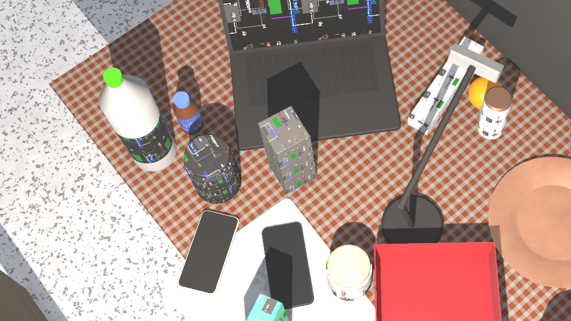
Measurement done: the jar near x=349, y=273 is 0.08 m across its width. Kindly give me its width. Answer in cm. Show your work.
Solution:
Physical span = 8.0 cm (as stated)
No estimate is needed, so the answer is 8.0 cm.
